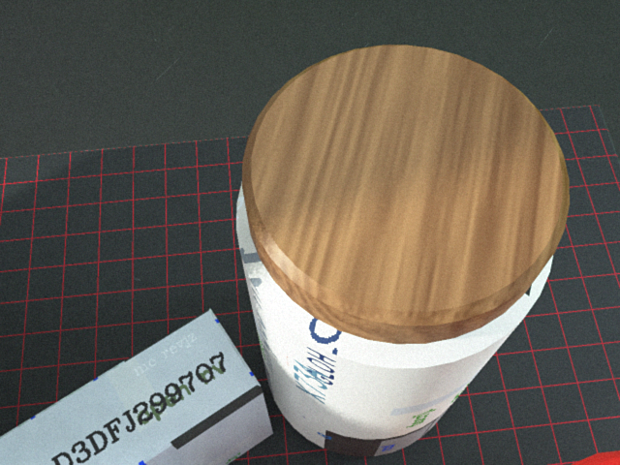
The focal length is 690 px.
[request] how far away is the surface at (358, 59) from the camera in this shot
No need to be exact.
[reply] 15 cm
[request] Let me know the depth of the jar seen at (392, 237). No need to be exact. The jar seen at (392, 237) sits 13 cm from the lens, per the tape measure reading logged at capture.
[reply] 13 cm
